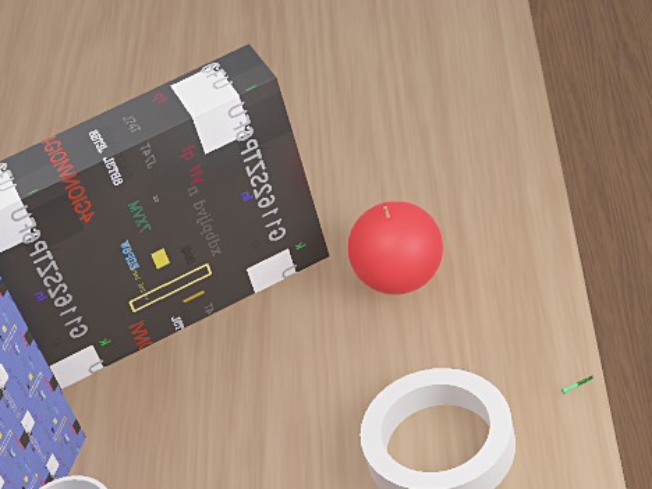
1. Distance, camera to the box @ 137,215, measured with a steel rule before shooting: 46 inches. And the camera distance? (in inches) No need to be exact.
46 inches
